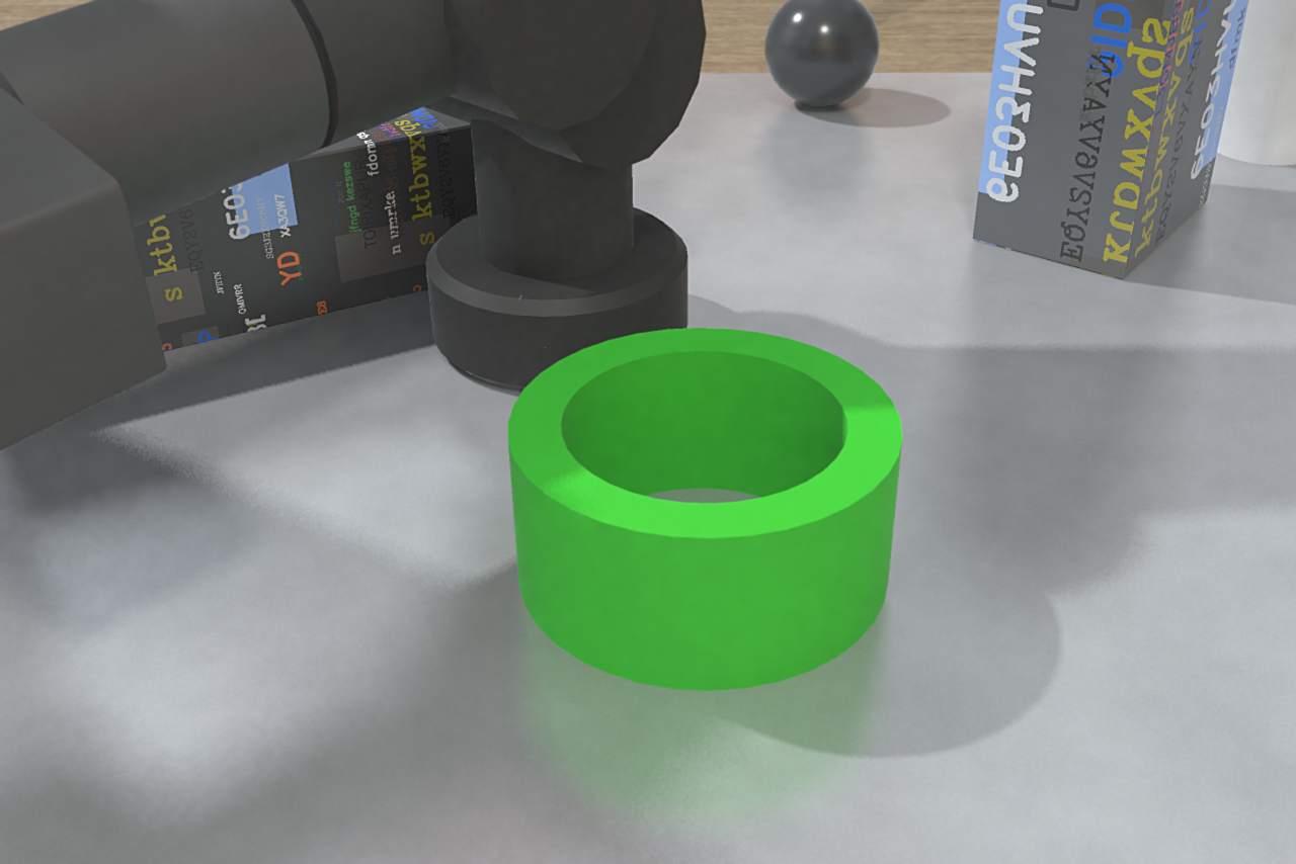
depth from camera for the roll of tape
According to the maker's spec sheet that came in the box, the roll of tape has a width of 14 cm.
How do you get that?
Real size = 14.0 cm, as given
Endpoints: (513, 509), (895, 509)
Size in pixels = 895 - 513 = 382 px
Focal length ≈ 1440 px
Distance = focal length * real size / size in pixels = 1440 * 14.0 / 382 = 52.8 cm
